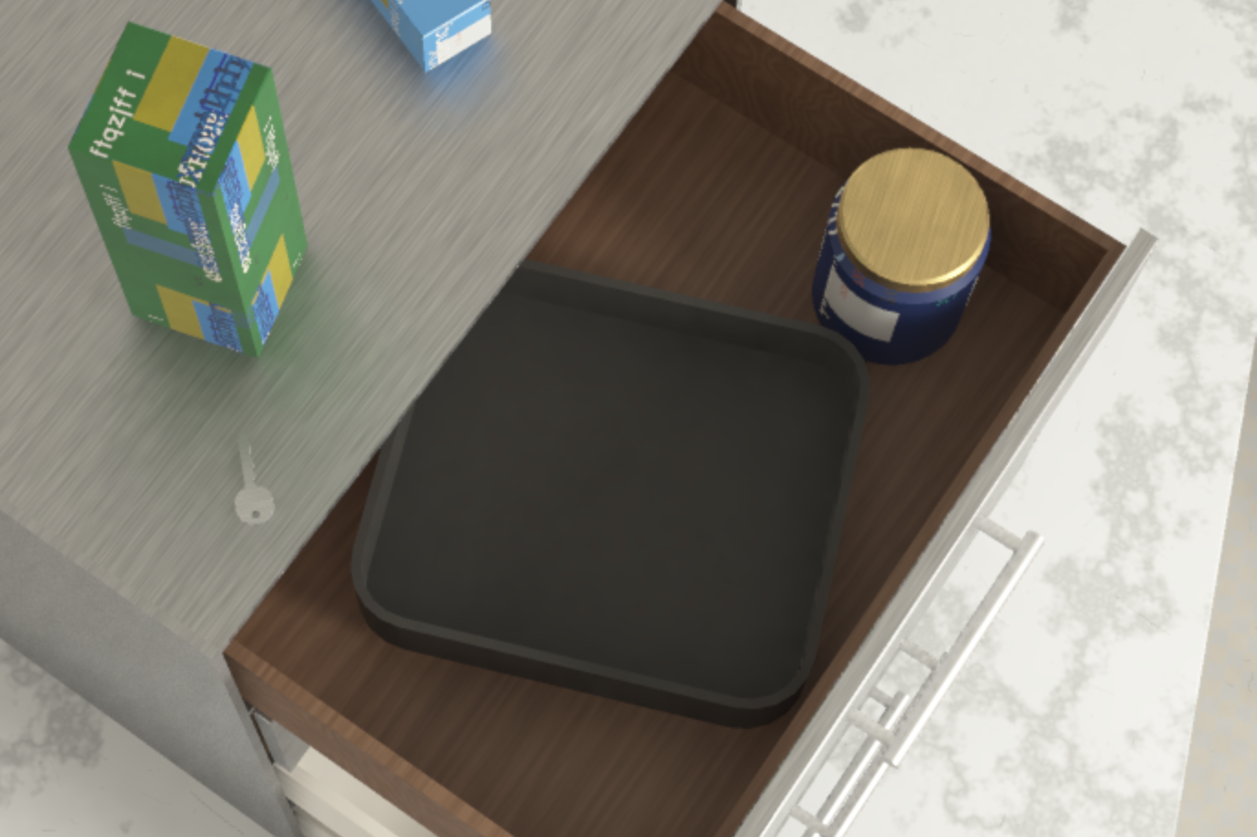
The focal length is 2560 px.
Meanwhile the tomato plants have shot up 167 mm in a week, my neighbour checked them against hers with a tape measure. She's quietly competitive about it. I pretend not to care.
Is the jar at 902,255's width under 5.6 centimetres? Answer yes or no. no
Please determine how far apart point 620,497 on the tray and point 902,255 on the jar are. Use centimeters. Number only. 20.9
